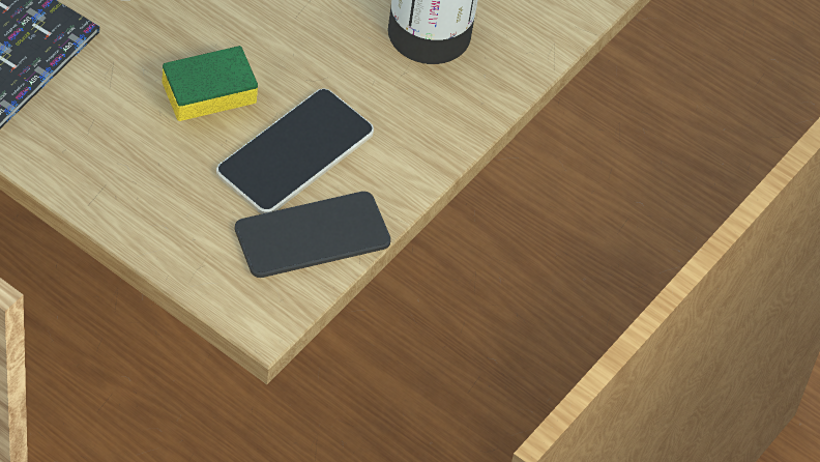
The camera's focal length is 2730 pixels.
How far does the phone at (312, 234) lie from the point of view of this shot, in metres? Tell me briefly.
The distance from the camera to the phone at (312, 234) is 2.7 meters.

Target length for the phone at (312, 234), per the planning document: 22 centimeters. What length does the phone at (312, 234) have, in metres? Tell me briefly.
The true length of the phone at (312, 234), not its pixel size, is 0.15 meters.

